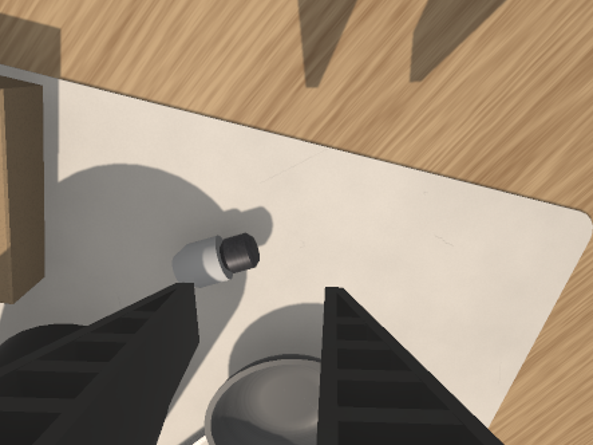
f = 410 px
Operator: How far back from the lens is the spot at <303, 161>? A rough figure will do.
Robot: Approx. 18 cm.
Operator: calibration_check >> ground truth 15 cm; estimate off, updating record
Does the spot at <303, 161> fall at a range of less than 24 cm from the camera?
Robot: Yes.
